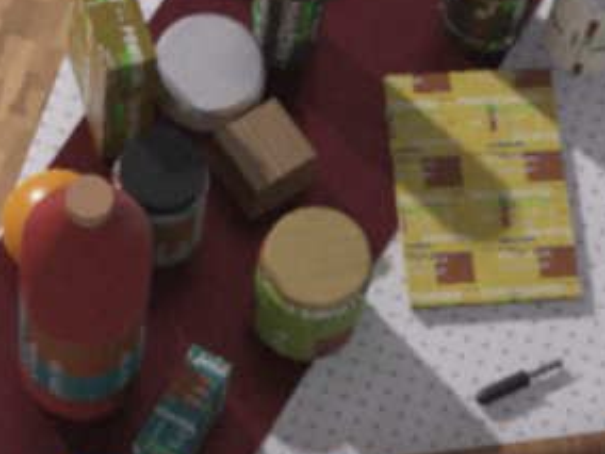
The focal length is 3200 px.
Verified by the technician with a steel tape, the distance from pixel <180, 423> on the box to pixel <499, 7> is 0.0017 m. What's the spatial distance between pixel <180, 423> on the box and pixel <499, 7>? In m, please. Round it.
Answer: Roughly 0.4 m. The 0.0017 m figure must have the wrong number or unit.
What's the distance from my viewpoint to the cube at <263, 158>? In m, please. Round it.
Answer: About 2.4 m
